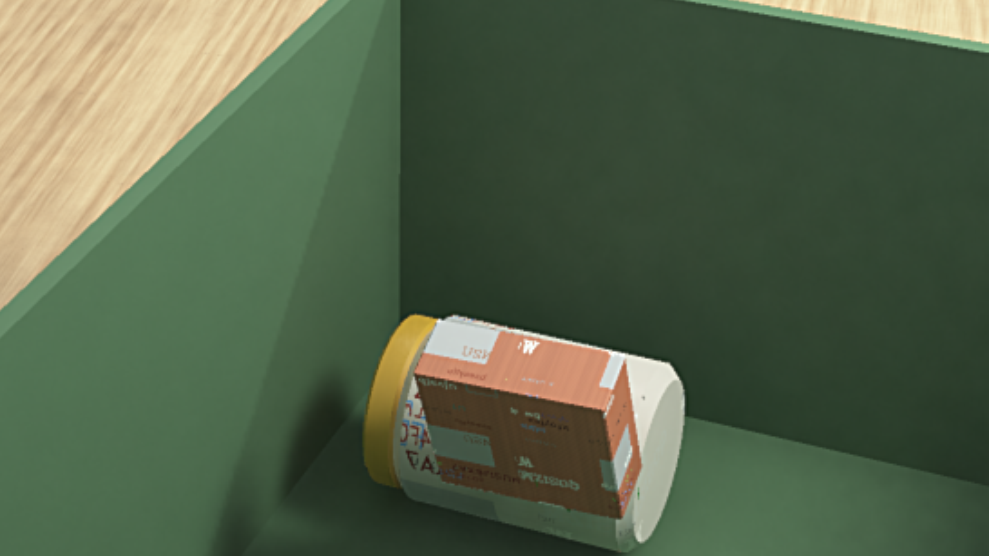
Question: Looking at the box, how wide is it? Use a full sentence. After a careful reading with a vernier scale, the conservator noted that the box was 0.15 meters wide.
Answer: The physical width of the box comes out to 0.15 meters.

